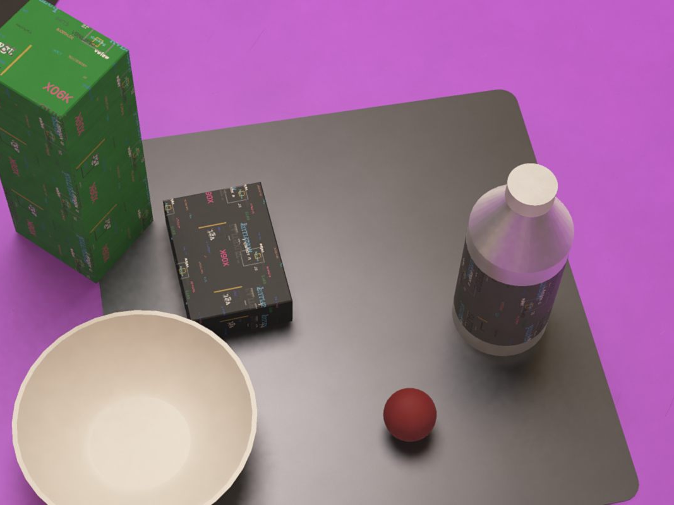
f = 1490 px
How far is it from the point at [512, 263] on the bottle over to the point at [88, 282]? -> 11.9 in
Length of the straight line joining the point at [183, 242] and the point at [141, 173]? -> 2.2 in
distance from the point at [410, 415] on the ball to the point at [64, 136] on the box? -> 10.9 in
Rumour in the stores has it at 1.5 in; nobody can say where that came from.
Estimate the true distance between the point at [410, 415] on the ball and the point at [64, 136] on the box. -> 10.9 in
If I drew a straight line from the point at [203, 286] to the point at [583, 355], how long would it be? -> 10.3 in
